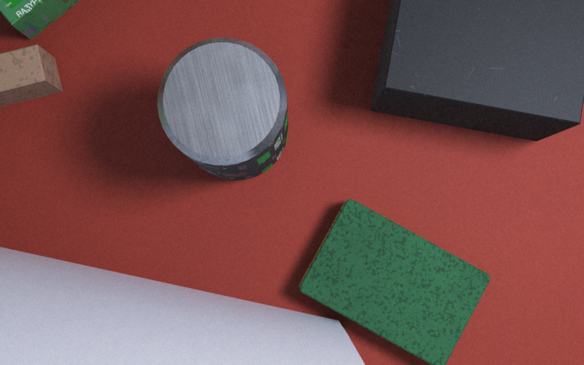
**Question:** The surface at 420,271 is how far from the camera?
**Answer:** roughly 469mm

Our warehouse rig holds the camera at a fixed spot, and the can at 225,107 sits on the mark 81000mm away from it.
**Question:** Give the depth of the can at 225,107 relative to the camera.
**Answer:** About 391mm, going by the photo. Is 81000mm a typo?

